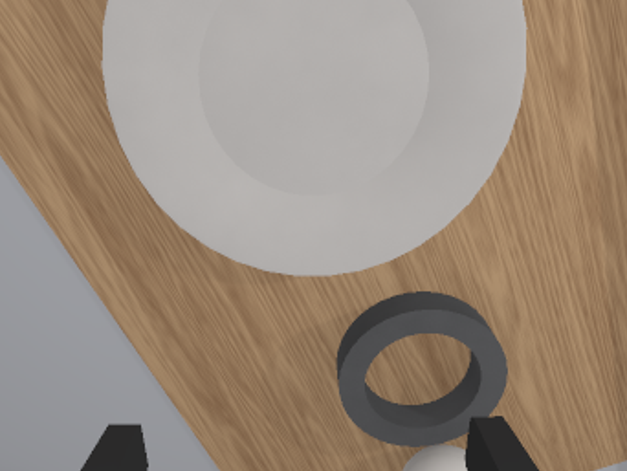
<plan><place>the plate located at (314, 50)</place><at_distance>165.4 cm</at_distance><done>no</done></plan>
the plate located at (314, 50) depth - 28.3 cm
